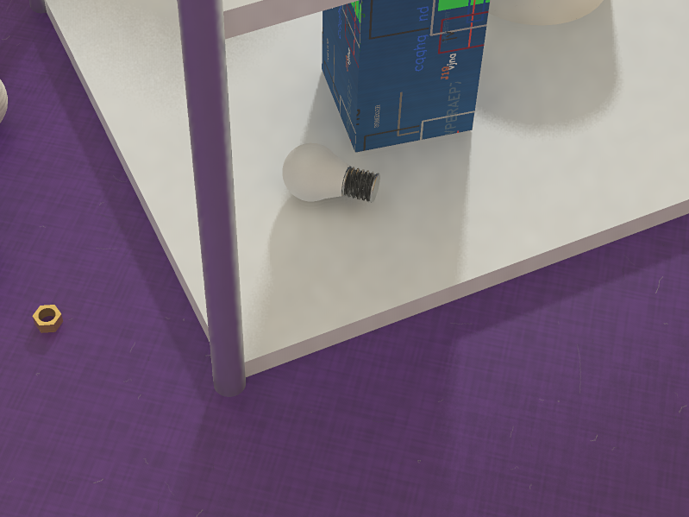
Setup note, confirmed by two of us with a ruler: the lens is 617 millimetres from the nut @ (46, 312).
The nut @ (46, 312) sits 617 millimetres from the camera.
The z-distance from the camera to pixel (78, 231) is 652 millimetres.
